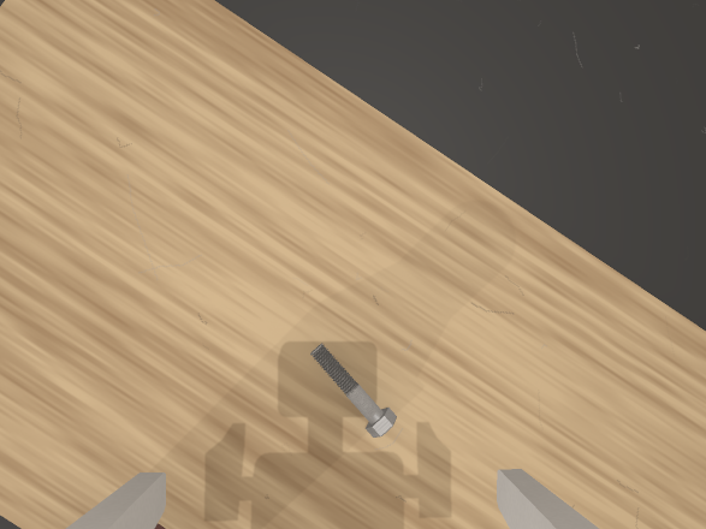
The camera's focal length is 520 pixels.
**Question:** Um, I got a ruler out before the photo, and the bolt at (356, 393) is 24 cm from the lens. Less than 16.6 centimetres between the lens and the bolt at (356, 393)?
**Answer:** No

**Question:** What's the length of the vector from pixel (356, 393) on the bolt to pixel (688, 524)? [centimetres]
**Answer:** It comes to 17.7 centimetres.

